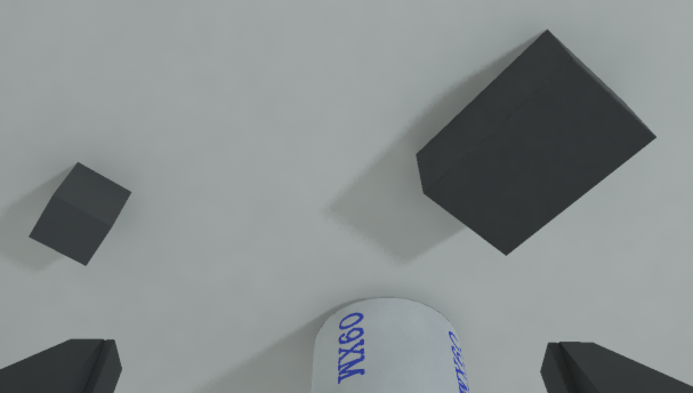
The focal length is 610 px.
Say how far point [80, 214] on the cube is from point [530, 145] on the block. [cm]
17.7 centimeters

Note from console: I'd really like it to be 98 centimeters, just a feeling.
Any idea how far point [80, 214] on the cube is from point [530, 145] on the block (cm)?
17.7 centimeters

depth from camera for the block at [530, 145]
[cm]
22.1 centimeters

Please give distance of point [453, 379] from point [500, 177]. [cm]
9.6 centimeters

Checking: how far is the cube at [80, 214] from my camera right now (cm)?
24.5 centimeters

